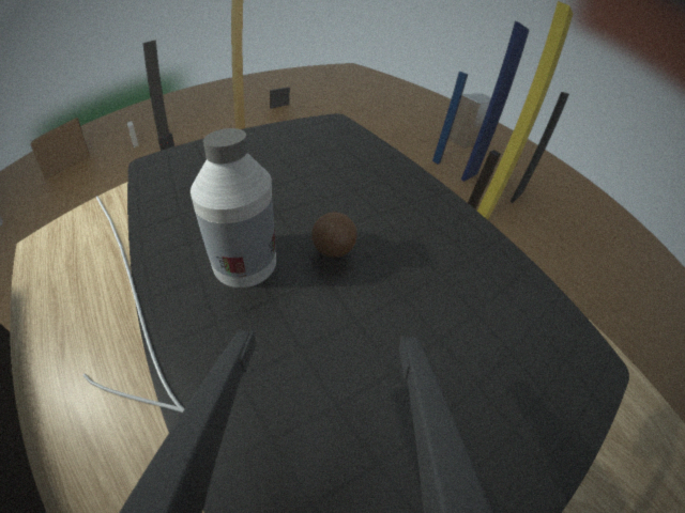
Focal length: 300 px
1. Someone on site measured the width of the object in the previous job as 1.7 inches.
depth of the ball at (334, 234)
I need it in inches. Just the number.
10.2
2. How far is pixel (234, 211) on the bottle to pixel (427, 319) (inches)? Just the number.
7.2
